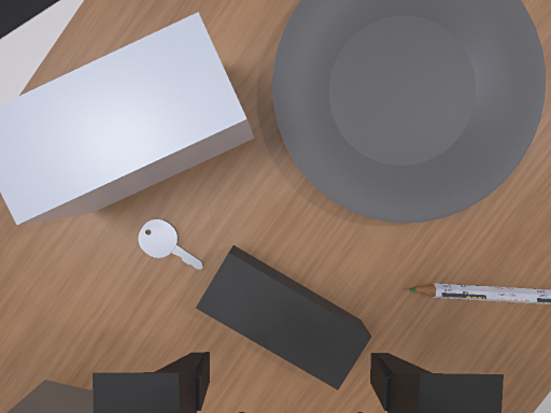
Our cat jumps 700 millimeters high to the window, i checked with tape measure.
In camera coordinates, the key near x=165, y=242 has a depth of 251 millimeters.
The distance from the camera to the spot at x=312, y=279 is 257 millimeters.
